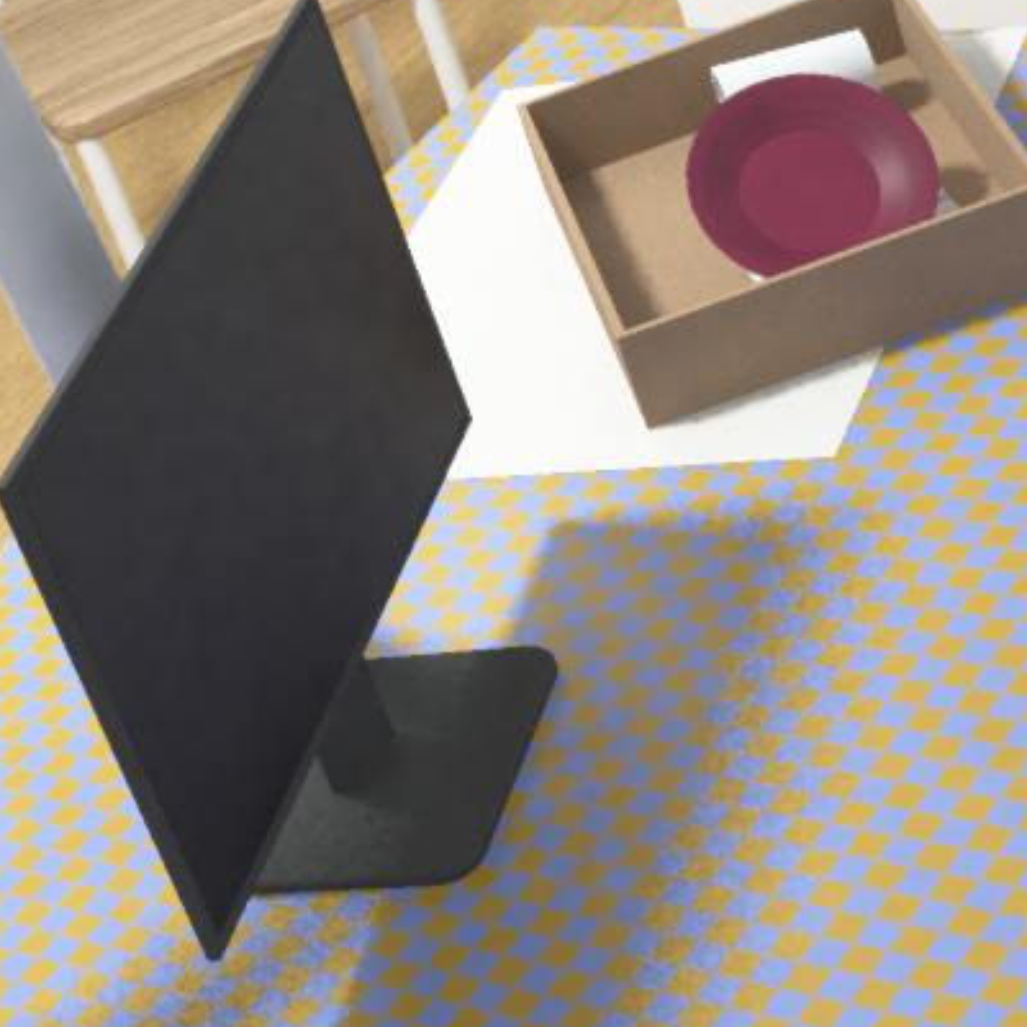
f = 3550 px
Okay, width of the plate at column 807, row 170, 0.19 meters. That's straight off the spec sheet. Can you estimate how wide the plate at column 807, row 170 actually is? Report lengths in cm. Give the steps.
Actual size ≈ 19.0 cm (from the question)
No estimate is needed, so the answer is 19.0 cm.
